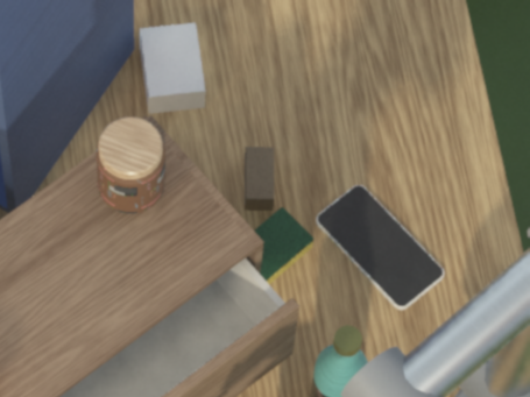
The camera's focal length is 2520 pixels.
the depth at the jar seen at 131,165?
2.57 metres
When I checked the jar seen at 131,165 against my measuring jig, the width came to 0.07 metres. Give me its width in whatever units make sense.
0.07 metres
